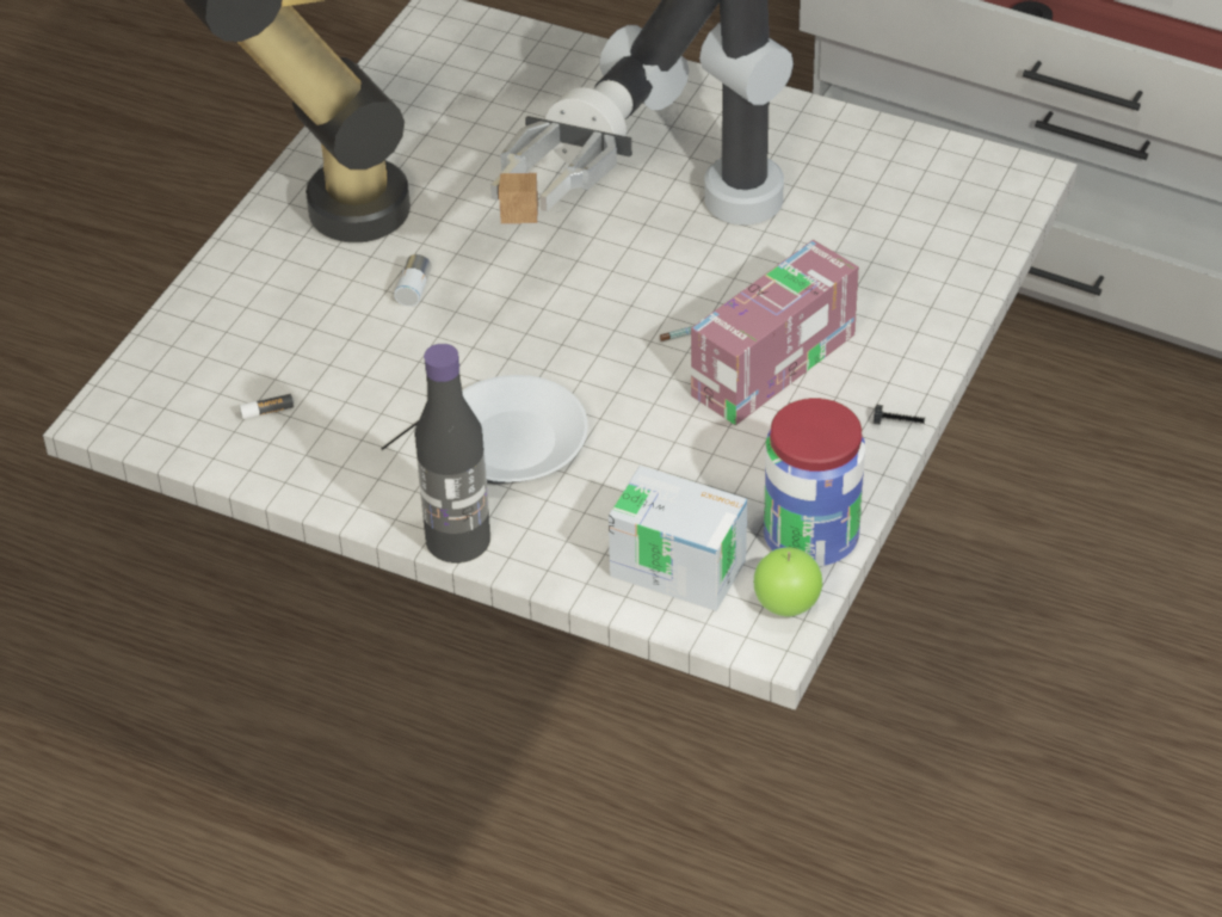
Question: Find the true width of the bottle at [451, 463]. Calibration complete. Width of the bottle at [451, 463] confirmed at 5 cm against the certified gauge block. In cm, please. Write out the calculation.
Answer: Physical size ≈ 5.0 cm (your figure)
No estimate is needed, so the answer is 5.0 cm.
